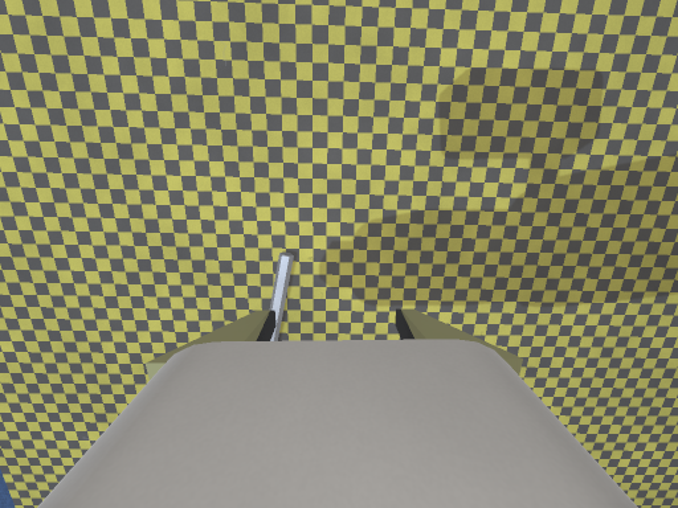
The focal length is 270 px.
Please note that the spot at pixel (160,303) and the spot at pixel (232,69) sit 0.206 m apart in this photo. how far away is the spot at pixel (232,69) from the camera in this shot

The camera is 0.201 m from the spot at pixel (232,69).

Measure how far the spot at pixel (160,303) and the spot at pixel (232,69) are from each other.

The stated value is 0.206 m.

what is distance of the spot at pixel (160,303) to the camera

That's 0.249 m.

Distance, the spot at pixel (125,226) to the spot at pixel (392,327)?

0.251 m

